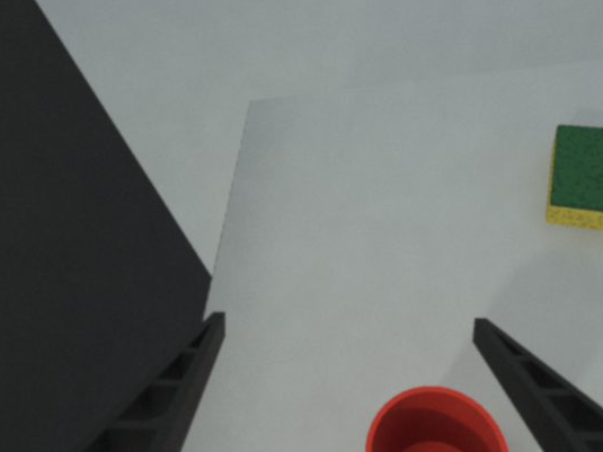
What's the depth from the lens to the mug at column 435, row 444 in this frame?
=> 32.5 cm.
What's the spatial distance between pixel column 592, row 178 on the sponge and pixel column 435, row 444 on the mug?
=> 23.7 cm.
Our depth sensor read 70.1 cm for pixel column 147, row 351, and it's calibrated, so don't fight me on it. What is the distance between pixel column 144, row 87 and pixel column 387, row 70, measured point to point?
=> 90.1 cm.
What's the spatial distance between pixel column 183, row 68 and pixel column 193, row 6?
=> 46.9 cm.
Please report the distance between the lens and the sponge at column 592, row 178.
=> 39.4 cm.
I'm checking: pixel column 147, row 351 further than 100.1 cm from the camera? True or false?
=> False.
